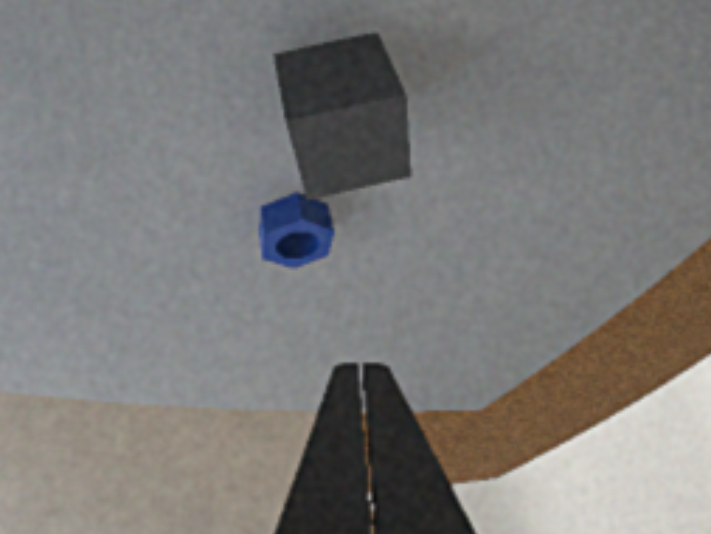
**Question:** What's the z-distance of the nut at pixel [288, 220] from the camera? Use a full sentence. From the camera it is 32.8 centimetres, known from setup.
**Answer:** The scene depth at the nut at pixel [288, 220] is 32.8 centimetres.

